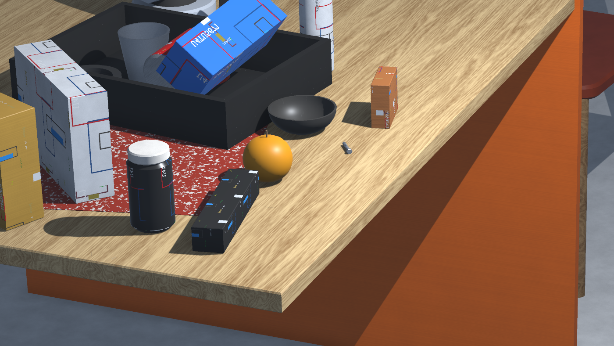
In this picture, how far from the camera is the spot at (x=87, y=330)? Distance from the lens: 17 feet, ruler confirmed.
According to the information above, 17 feet.
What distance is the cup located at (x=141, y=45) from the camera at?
Depth: 13.3 feet.
